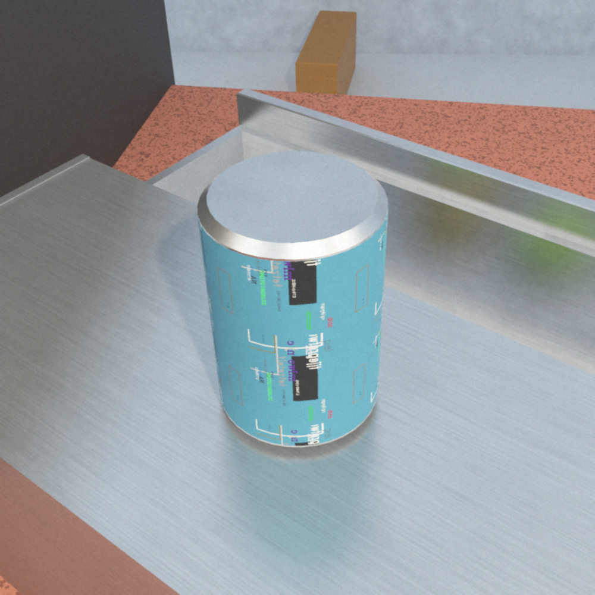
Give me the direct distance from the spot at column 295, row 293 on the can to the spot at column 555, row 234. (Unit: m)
about 0.3 metres
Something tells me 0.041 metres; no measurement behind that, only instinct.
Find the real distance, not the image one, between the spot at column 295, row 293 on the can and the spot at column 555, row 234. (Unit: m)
about 0.3 metres
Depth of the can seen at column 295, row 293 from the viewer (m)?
about 0.29 metres
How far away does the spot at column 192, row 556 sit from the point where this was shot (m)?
about 0.31 metres
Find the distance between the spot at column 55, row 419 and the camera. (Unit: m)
about 0.366 metres
